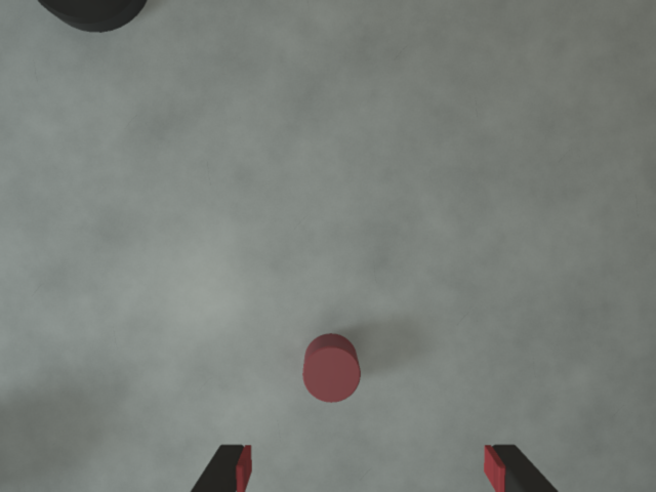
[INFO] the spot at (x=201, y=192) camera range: 365 mm
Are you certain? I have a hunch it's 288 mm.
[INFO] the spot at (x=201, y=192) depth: 365 mm
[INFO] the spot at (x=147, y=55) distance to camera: 356 mm
